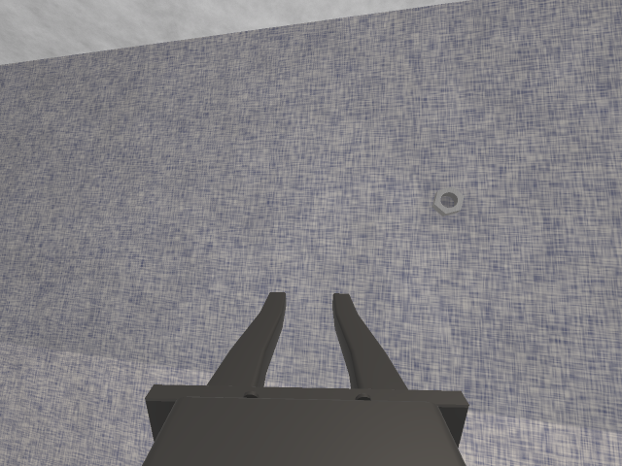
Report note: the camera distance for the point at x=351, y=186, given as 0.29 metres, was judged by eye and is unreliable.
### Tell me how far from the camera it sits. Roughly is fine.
0.33 metres

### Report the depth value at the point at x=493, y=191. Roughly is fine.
0.3 metres

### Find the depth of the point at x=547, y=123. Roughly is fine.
0.29 metres

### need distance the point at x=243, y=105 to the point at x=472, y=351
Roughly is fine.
0.39 metres

